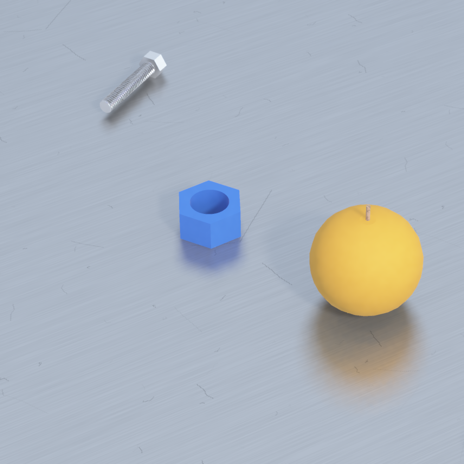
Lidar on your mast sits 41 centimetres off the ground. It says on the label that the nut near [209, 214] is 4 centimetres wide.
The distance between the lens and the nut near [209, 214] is 120 centimetres.
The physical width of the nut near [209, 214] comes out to 4 centimetres.
